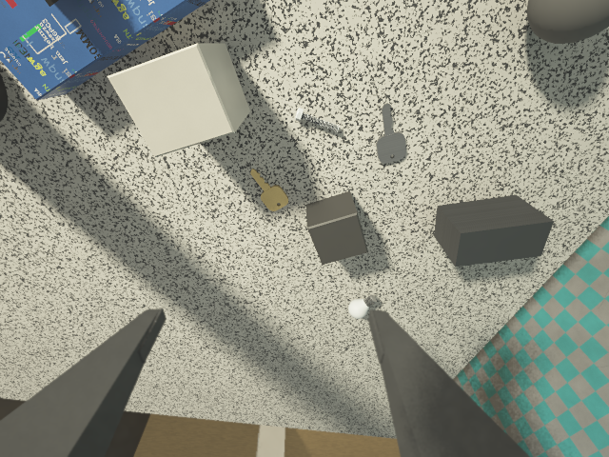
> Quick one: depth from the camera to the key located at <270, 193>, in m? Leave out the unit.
0.297
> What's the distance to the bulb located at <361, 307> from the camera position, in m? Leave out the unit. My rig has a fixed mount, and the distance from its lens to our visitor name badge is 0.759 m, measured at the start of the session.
0.368
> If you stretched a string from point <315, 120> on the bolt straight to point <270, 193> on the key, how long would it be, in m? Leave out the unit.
0.086
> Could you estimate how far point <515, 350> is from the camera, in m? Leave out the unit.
0.573
